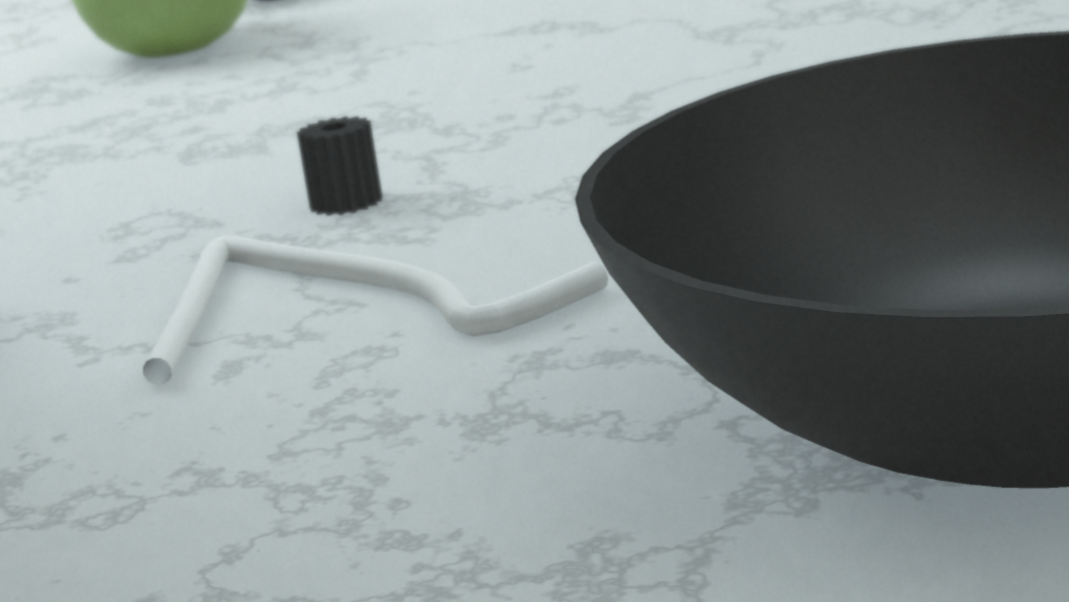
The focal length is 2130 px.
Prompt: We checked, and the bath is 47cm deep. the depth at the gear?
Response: 59.7cm

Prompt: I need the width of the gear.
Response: 2.1cm

